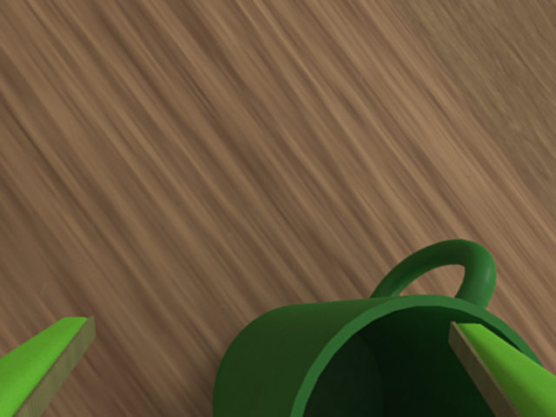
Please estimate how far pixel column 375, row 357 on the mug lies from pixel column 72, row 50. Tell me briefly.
Close to 20.7 centimeters.
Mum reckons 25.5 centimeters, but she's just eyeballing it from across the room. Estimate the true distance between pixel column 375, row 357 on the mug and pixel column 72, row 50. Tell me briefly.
About 20.7 centimeters, straight-line.
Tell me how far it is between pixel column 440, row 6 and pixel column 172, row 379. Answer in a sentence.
They're about 159.5 centimeters apart.
